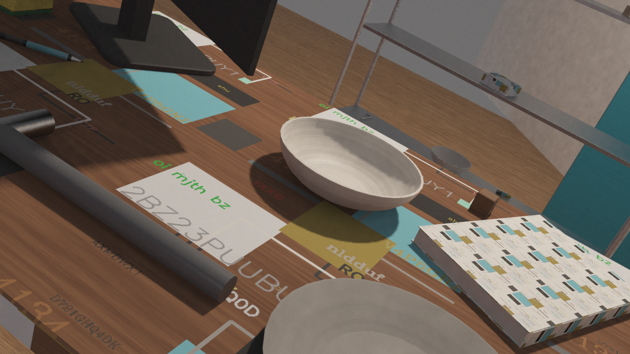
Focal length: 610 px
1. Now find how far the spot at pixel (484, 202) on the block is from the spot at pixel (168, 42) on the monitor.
53 cm
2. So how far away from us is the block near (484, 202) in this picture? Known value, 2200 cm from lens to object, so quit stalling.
Roughly 81.6 cm. The 2200 cm figure must have the wrong number or unit.
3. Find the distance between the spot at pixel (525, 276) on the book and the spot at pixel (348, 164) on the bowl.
25.5 cm
